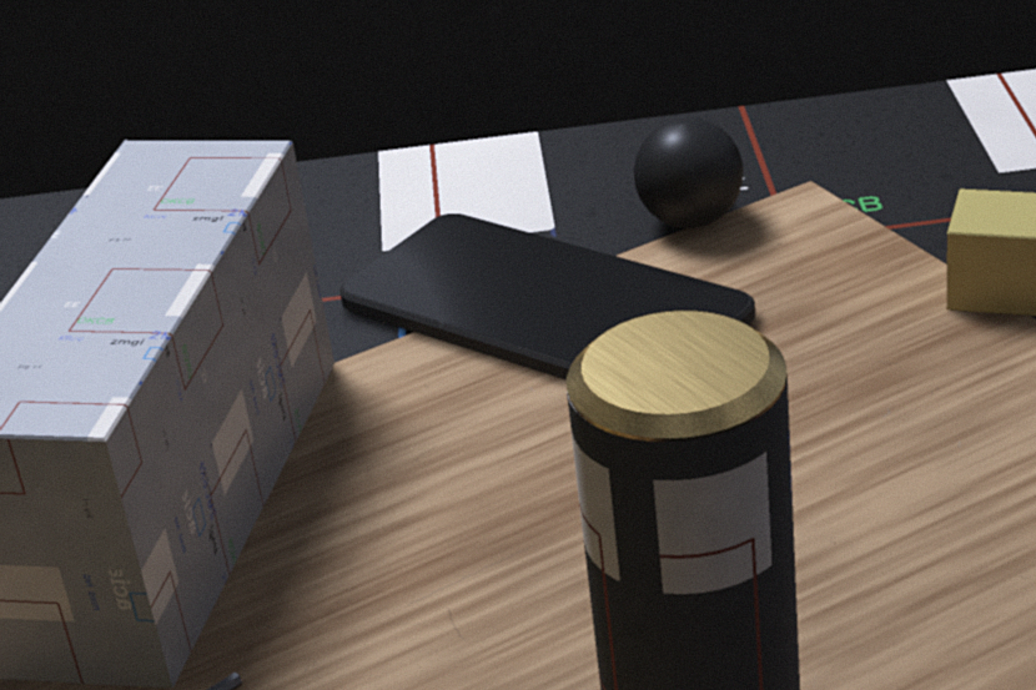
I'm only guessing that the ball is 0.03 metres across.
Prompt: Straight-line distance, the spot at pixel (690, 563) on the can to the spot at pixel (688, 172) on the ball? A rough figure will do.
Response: Roughly 0.32 metres

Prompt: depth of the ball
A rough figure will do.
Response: Roughly 0.79 metres

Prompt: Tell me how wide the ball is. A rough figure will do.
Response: Roughly 0.04 metres

